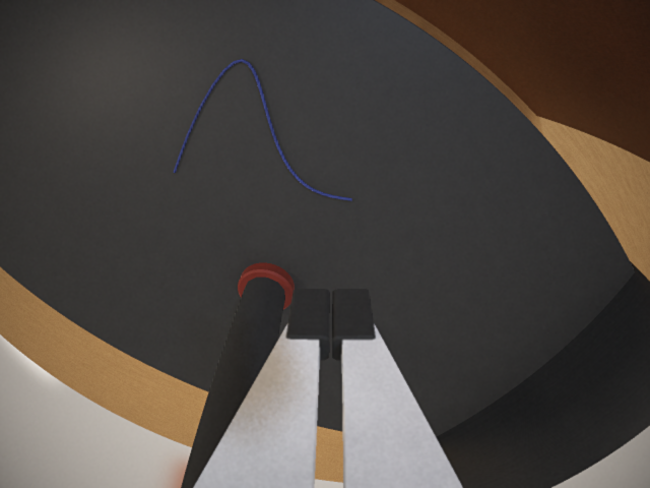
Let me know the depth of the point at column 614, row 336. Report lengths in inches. ~17.4in.
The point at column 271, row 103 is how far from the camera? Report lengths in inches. ~12.8in.
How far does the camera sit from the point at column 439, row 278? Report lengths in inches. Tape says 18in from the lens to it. 18in.
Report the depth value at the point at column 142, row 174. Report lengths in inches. ~14.8in.
